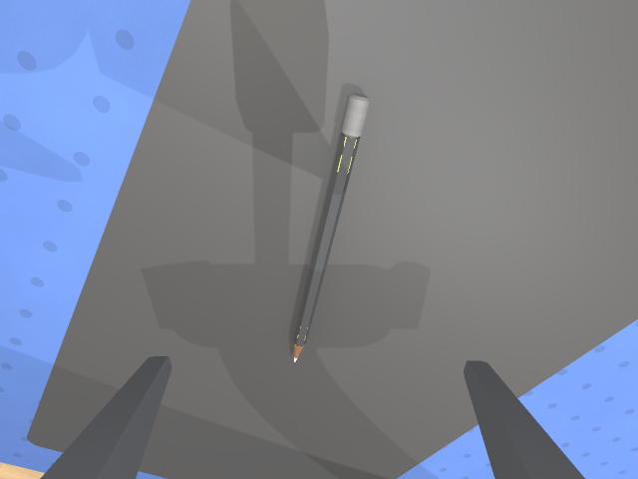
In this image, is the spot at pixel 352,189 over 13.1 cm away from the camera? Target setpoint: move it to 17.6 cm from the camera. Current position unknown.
yep
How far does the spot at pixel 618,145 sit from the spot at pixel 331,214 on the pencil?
11.9 cm
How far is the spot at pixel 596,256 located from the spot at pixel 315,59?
16.2 cm
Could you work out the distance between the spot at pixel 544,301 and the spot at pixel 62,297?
25.1 cm
